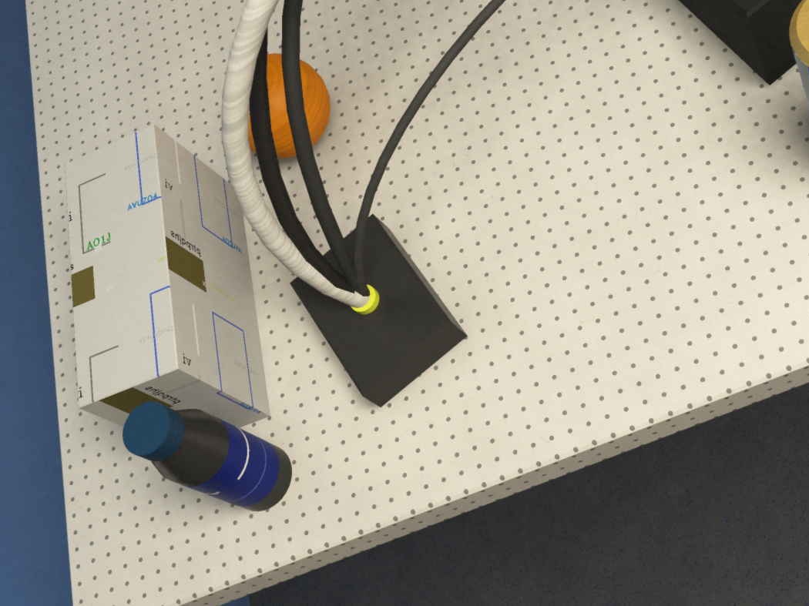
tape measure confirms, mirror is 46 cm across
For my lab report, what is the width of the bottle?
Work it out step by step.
Distance: about 67.2 cm
Edge pixels: (191, 488), (222, 420)
Size in pixels = sqrt((222 - 191)^2 + (488 - 420)^2) = 75 px
Focal length: about 1200 px
Actual size = distance * size in pixels / focal length = 67.2 * 75 / 1200 = 4.2 cm
